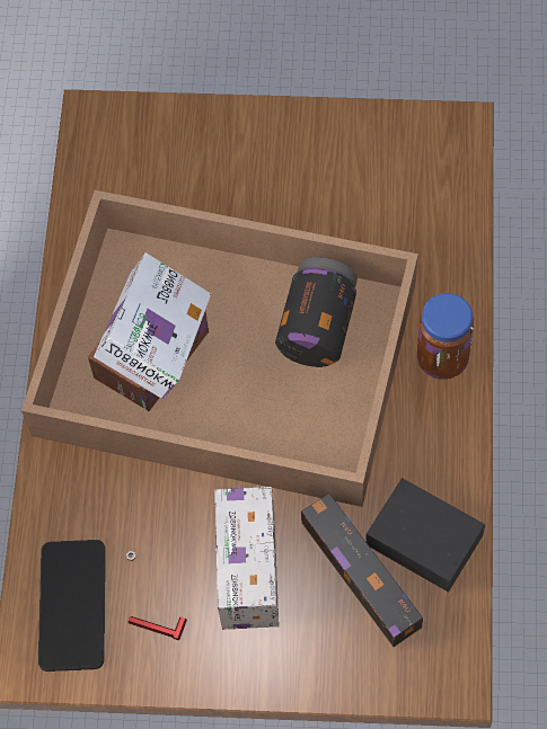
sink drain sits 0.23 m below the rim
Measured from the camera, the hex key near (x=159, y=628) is 2 m away.
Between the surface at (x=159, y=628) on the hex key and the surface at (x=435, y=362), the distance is 0.4 m.
